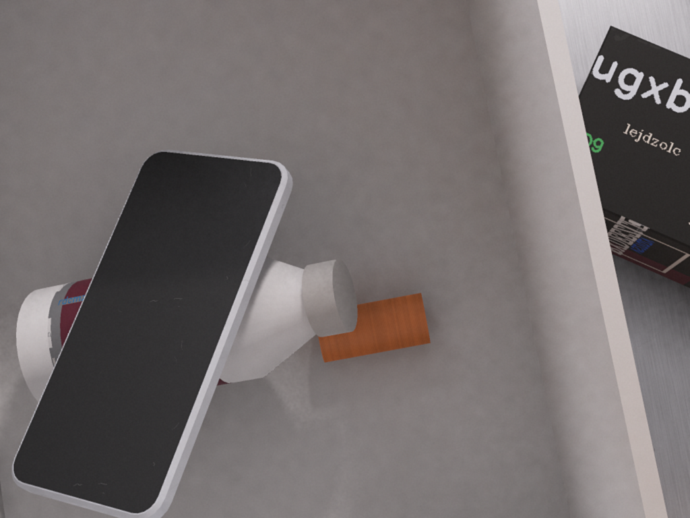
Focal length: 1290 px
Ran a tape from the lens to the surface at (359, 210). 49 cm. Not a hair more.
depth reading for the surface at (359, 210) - 49 cm
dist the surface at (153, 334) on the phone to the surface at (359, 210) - 10.7 cm
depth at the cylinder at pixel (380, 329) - 46.5 cm
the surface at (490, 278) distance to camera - 48.3 cm
